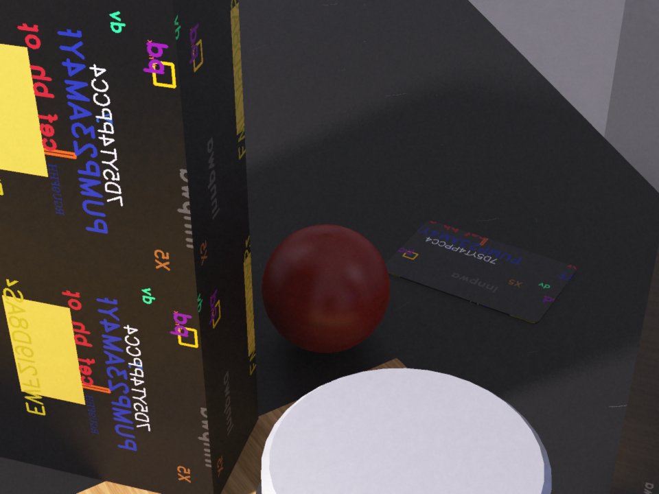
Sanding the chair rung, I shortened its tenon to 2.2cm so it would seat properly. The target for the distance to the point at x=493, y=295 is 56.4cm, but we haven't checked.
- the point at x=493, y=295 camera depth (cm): 56.9
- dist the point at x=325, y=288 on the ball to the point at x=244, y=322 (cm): 5.5
